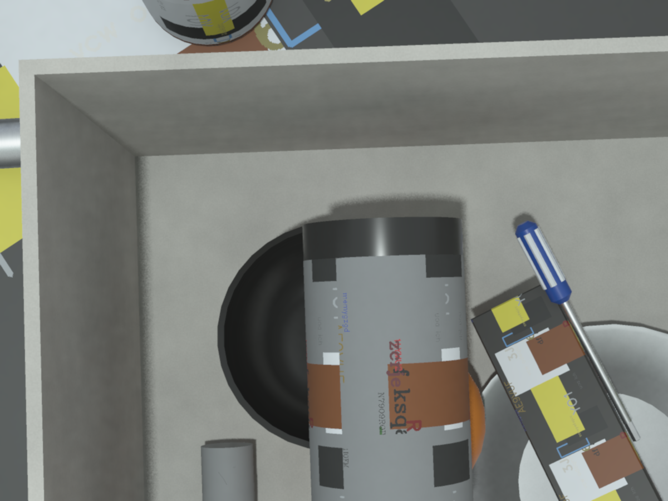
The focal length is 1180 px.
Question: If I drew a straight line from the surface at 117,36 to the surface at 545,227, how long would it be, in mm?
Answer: Around 257mm.

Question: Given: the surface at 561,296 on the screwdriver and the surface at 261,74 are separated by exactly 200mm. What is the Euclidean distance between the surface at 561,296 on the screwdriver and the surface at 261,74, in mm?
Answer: 200mm.

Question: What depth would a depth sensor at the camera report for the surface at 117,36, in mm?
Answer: Around 634mm.

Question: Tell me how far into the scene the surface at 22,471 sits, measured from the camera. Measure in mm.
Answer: Around 621mm.

